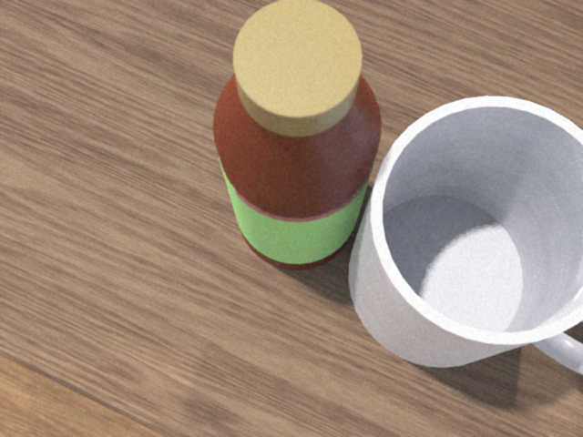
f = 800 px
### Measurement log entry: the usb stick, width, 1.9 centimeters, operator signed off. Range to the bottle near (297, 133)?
It's about 19.2 centimeters away.

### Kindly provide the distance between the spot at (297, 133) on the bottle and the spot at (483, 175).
About 11.8 centimeters apart.

